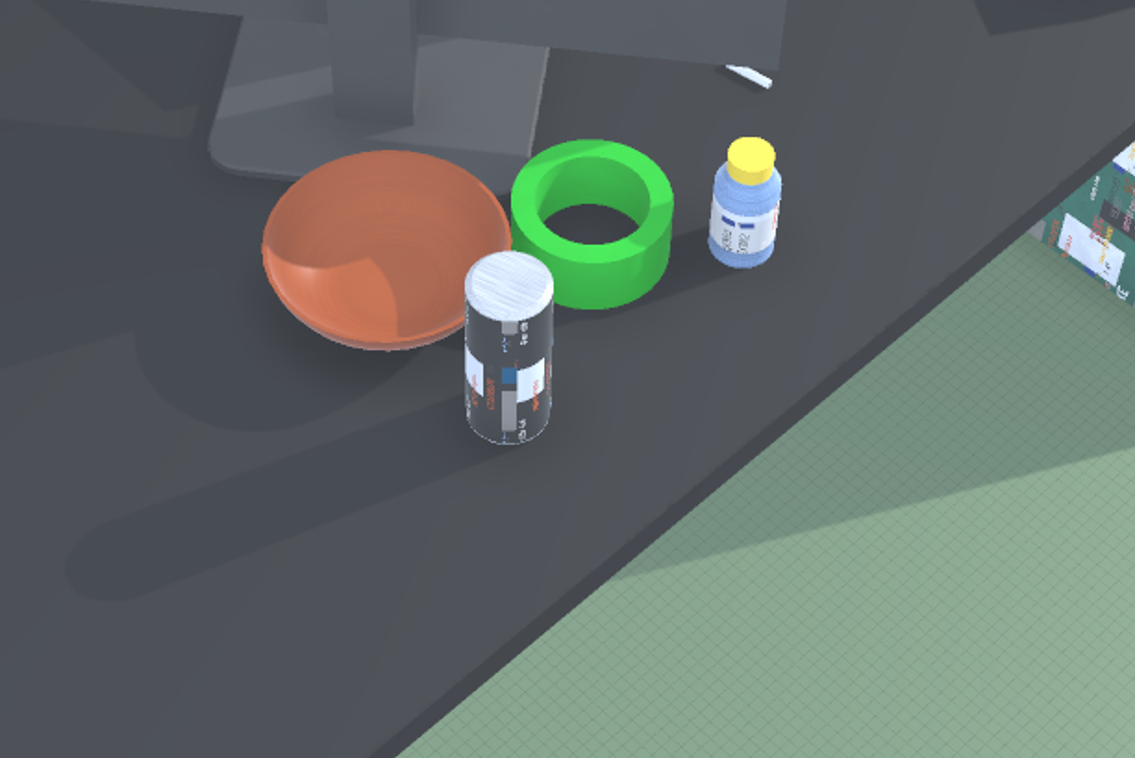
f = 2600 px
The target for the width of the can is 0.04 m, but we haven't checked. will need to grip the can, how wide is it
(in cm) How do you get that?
Depth ≈ 156.3 cm
Opposite edges: (465, 347), (550, 347)
Size in the image = 550 - 465 = 85 px
Actual size = depth · size in the image / focal length = 156.3 · 85 / 2600 = 5.1 cm
